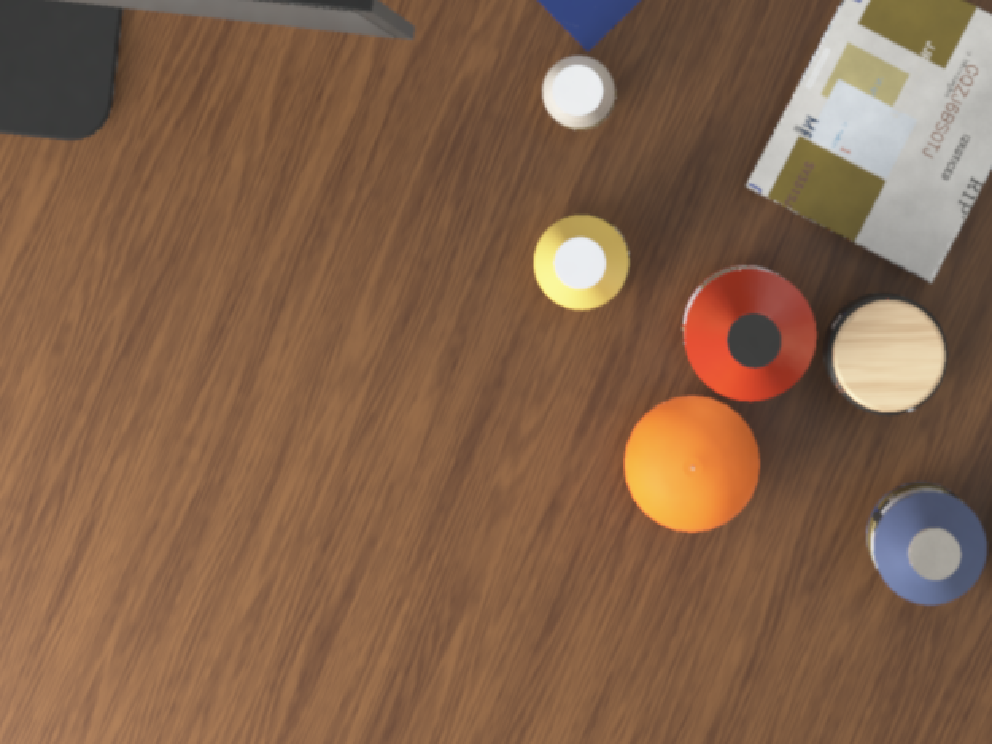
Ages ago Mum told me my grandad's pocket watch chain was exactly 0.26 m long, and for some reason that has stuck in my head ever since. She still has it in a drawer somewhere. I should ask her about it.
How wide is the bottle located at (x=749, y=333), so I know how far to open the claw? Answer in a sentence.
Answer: It measures about 0.07 m.
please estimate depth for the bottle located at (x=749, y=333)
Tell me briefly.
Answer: Estimated at 2.43 m.
